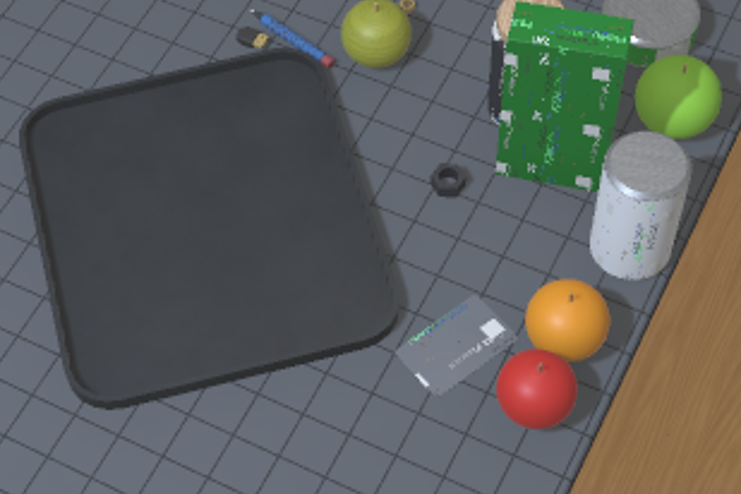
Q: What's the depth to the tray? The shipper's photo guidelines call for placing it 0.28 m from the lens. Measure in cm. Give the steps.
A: Real size ≈ 27.8 cm
Edge pixels: (43, 264), (362, 186)
Size in the image = sqrt((362 - 43)^2 + (264 - 186)^2) = 328 px
Focal length ≈ 1630 px
Depth = focal length * real size / size in the image = 1630 * 27.8 / 328 = 138.2 cm
